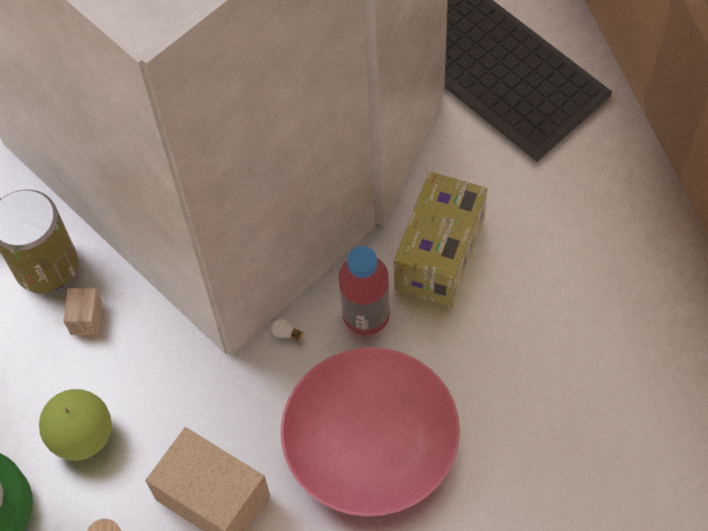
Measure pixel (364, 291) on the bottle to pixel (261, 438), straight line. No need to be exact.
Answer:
Around 0.2 meters.
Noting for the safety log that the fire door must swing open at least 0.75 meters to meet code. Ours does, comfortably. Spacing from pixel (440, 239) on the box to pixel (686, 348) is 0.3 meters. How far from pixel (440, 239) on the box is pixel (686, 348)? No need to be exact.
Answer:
0.3 meters.
